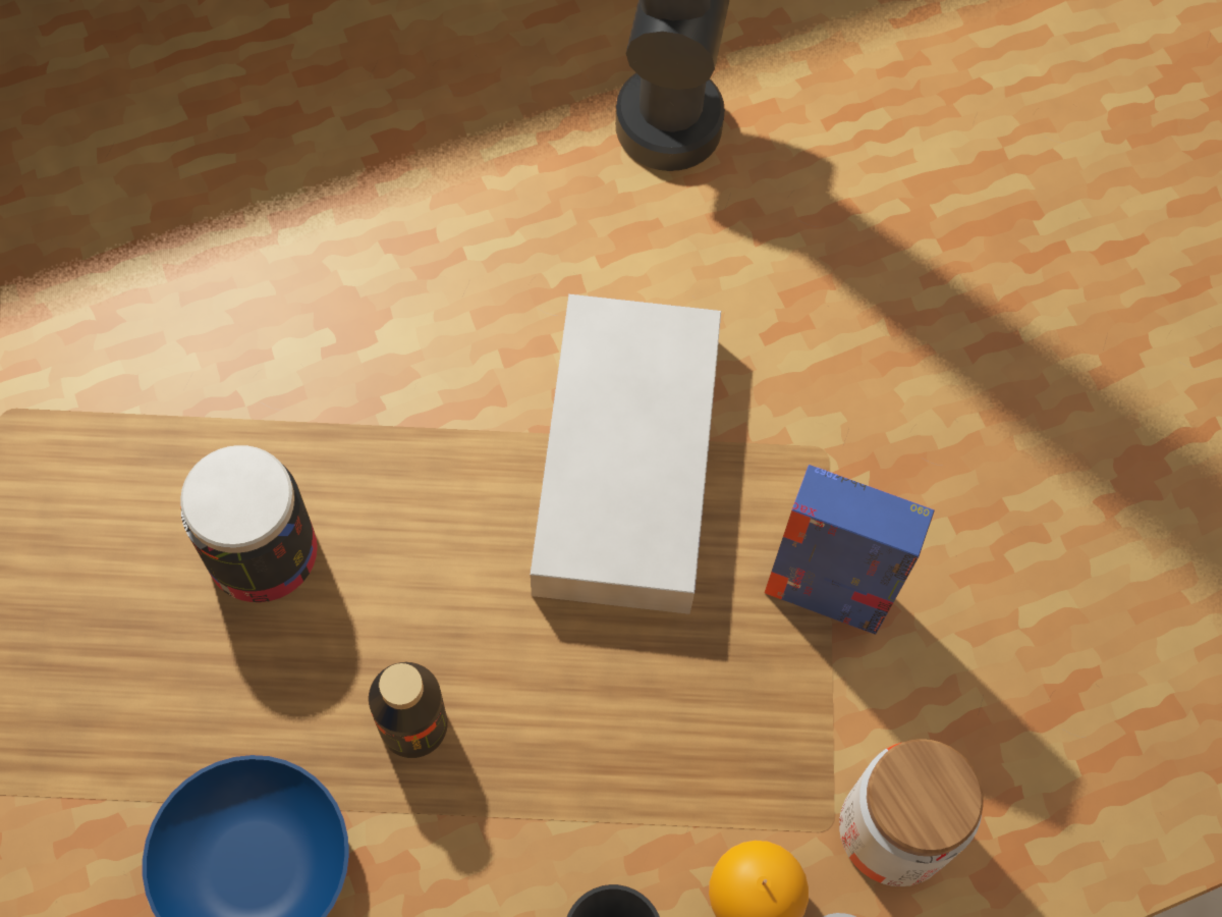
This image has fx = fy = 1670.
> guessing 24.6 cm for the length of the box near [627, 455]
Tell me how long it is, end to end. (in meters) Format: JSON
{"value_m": 0.253}
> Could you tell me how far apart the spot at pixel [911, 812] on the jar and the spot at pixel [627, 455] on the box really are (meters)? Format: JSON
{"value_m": 0.359}
